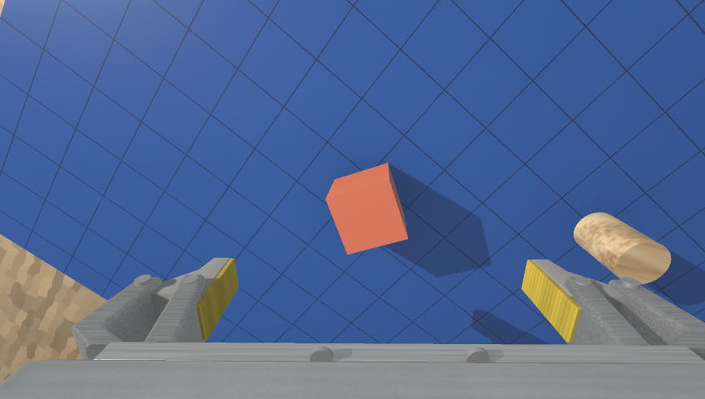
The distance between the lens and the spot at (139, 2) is 15.4 cm.
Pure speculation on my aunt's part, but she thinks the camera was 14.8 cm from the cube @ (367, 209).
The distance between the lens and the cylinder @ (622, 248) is 14.4 cm.
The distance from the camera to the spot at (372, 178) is 15.5 cm.
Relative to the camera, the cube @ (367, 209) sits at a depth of 14.9 cm.
